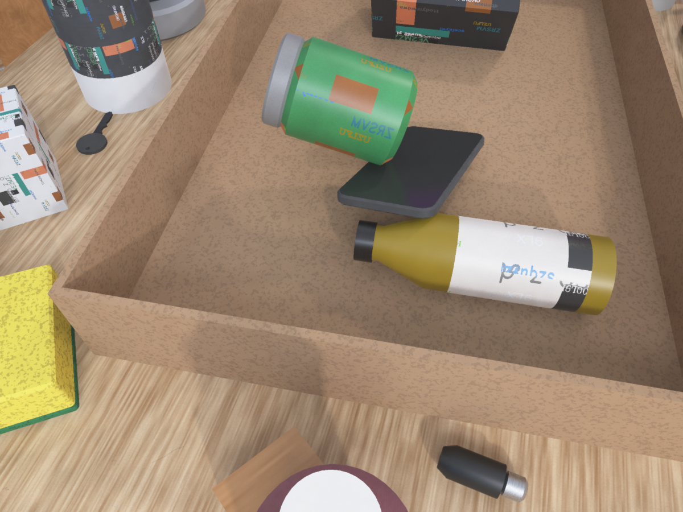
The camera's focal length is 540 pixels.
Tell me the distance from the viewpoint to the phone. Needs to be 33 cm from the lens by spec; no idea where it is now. That's 41.5 cm.
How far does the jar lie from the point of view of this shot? 37.8 cm.
